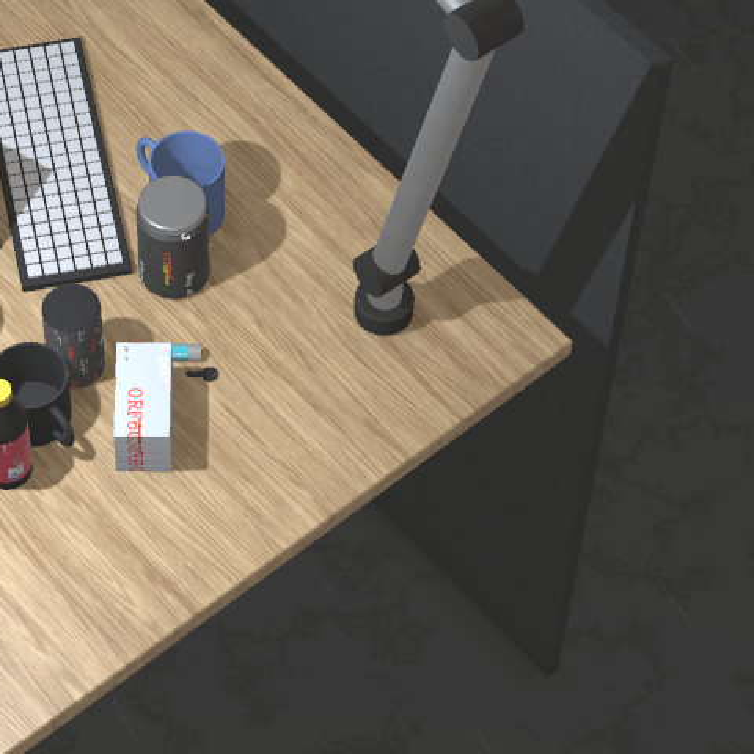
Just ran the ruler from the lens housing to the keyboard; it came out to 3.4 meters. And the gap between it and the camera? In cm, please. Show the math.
Distance ≈ 340.0 cm (from the question)
No estimate is needed, so the answer is 340.0 cm.
